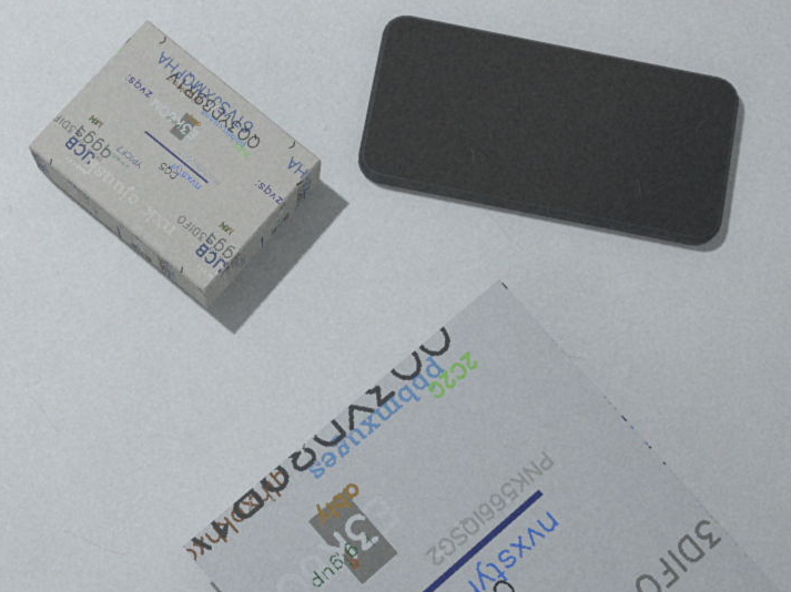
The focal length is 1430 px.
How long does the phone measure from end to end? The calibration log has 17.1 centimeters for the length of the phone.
17.1 centimeters
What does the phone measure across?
8.4 centimeters
